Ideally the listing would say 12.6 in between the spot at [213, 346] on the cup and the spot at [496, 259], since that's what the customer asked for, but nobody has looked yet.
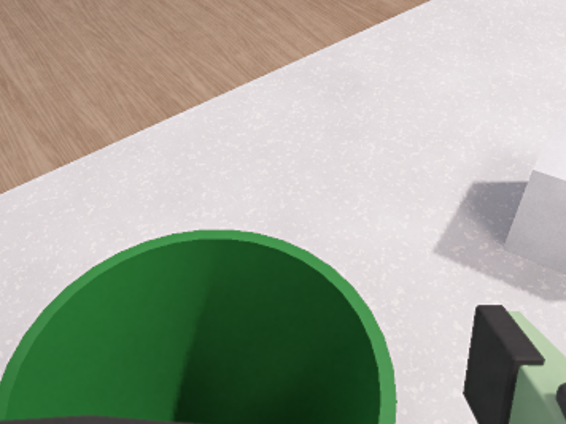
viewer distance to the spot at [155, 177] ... 11.2 in
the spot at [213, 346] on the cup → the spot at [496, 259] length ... 5.3 in
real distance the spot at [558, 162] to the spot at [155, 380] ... 6.3 in
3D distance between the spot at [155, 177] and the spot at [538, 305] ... 7.2 in
